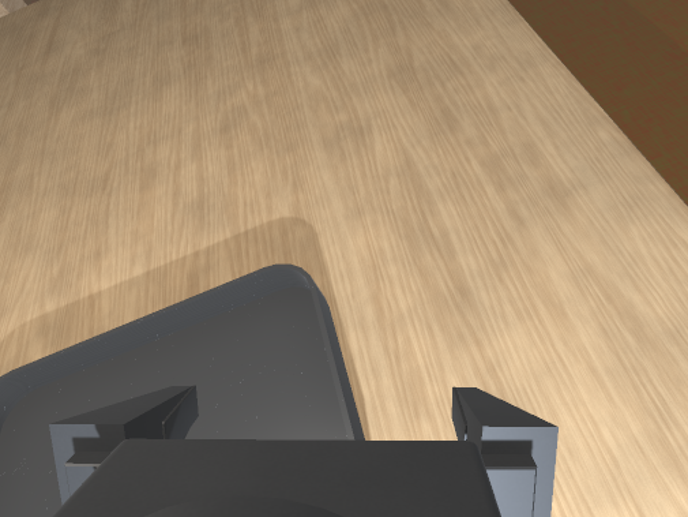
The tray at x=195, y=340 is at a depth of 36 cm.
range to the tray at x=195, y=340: 36 cm
